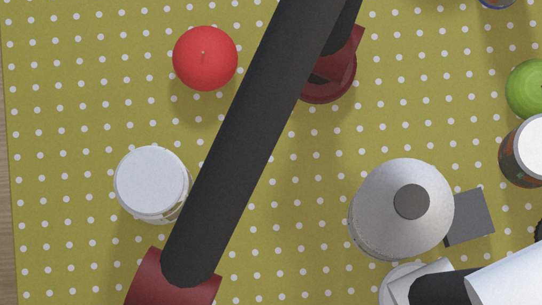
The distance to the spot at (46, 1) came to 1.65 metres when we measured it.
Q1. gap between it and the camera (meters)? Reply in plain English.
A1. The depth of the spot at (46, 1) is 1.65 metres.

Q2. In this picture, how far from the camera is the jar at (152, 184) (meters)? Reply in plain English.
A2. The z-distance from the camera to the jar at (152, 184) is 1.5 metres.

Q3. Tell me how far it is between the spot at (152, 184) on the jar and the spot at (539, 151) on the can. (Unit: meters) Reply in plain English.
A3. Between the spot at (152, 184) on the jar and the spot at (539, 151) on the can, the distance is 0.38 metres.

